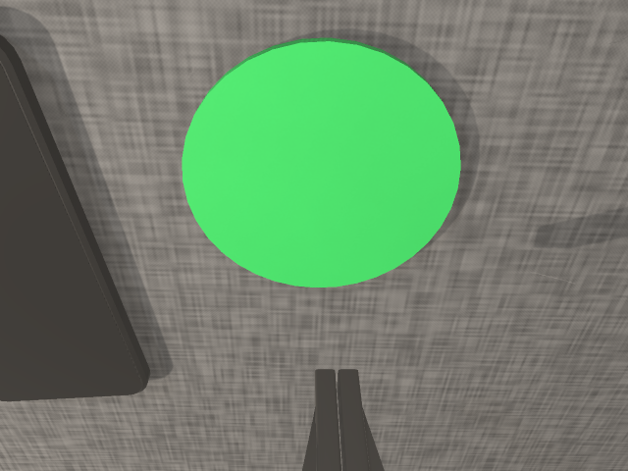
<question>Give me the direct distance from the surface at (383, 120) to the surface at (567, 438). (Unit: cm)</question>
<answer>21.2</answer>
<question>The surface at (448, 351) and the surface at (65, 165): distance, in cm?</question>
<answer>17</answer>
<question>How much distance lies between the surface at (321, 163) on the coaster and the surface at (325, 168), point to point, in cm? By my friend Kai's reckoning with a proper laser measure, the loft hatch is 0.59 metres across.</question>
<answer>0.2</answer>
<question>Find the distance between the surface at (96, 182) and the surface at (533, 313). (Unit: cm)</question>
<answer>17.6</answer>
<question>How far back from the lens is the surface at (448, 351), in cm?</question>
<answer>21.7</answer>
